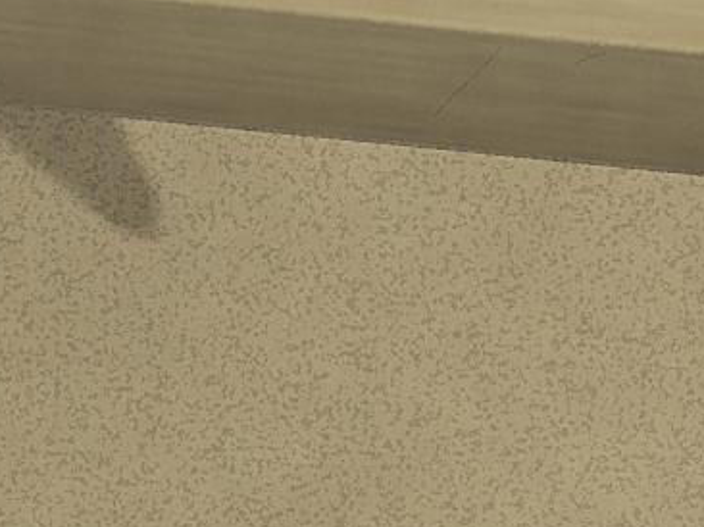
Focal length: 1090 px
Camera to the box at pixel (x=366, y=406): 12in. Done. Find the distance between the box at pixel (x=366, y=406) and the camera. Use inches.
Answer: 12in
